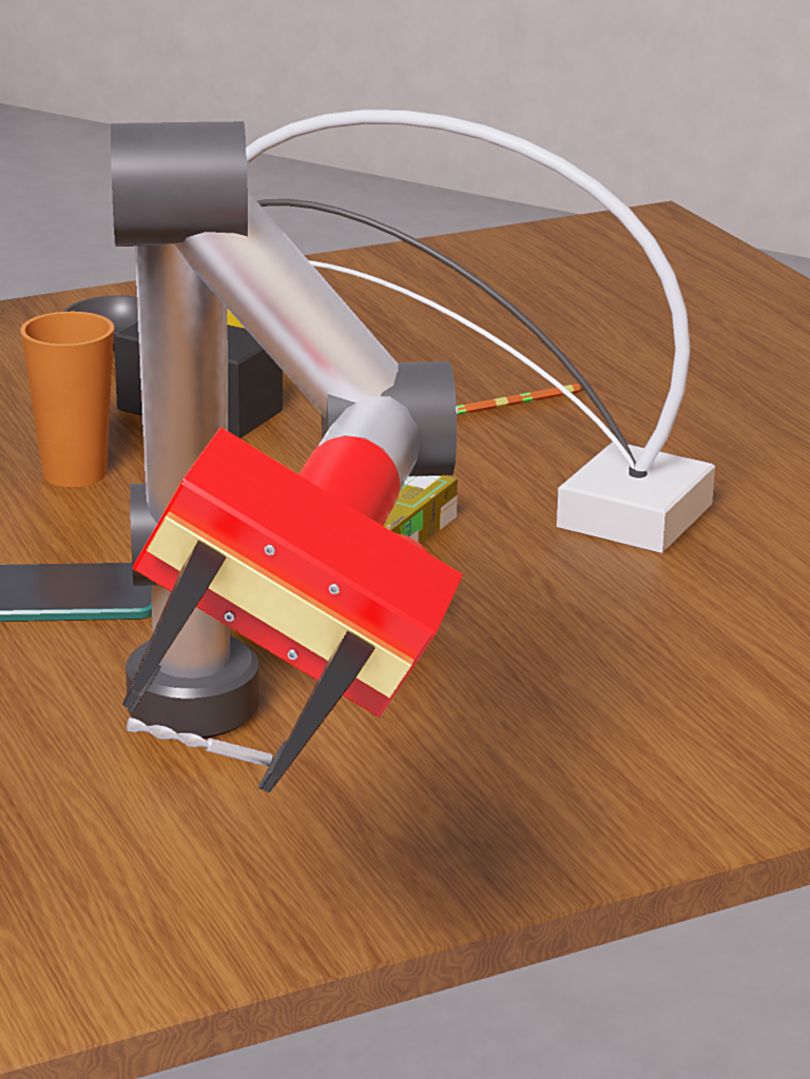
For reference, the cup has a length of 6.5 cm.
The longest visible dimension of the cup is 6.5 cm.
